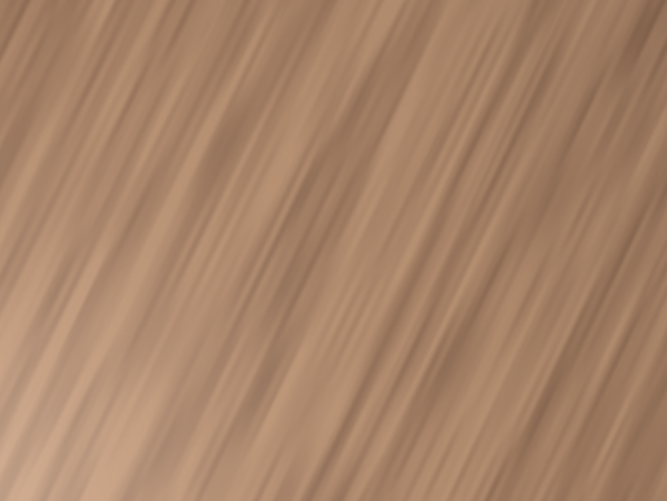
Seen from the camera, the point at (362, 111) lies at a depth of 29 cm.
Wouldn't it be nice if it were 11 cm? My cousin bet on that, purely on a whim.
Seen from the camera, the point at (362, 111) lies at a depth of 29 cm.
